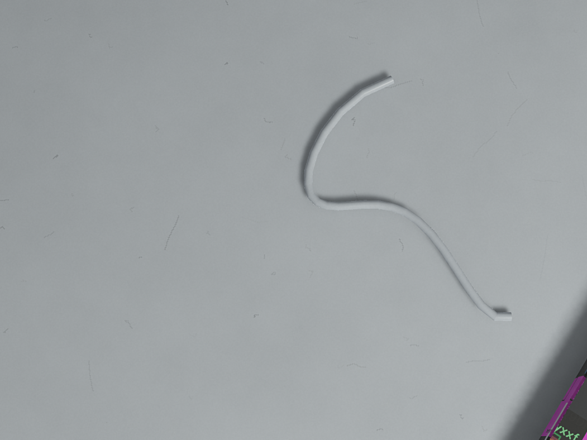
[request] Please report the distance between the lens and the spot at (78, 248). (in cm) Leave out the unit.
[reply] 42.8
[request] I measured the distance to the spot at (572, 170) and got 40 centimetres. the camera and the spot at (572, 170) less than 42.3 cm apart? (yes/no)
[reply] yes
